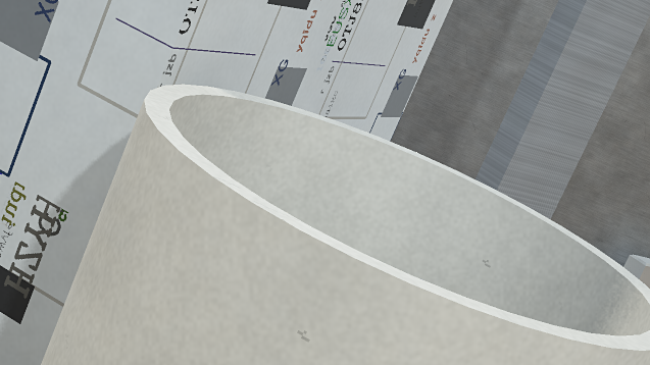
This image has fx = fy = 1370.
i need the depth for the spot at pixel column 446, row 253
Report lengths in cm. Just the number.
19.2
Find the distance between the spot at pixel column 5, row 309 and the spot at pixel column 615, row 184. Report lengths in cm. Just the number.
239.7
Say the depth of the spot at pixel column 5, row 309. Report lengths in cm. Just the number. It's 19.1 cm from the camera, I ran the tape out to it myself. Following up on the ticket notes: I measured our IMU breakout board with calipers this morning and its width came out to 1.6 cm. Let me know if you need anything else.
19.1
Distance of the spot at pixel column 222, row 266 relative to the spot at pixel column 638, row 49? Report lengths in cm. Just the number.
240
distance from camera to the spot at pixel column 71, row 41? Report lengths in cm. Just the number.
18.4
